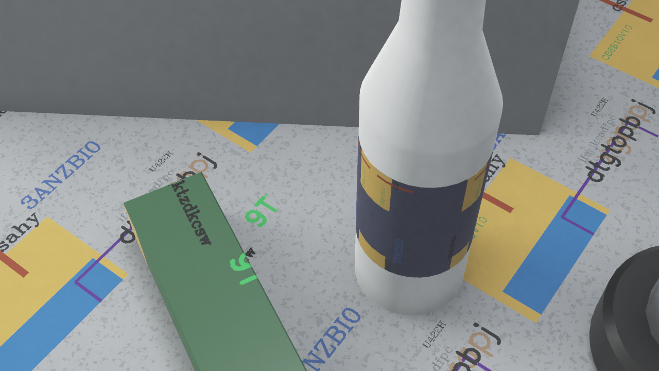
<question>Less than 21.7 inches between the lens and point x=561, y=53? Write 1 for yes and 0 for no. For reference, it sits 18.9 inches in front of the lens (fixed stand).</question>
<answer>1</answer>
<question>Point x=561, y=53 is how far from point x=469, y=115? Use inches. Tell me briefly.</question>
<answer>Straight line: 6.4 inches.</answer>
